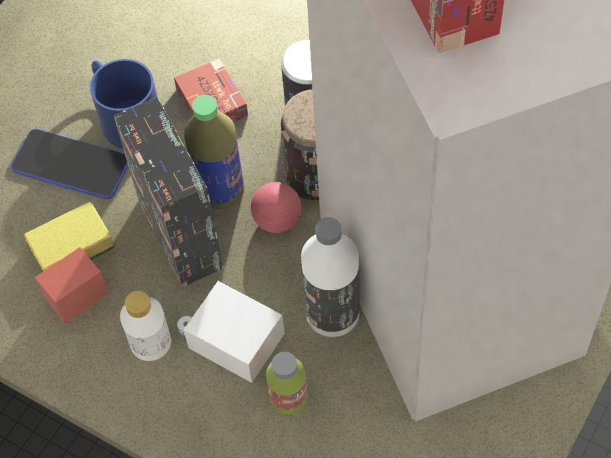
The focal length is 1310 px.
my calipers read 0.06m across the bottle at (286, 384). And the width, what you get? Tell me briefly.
0.06m wide.
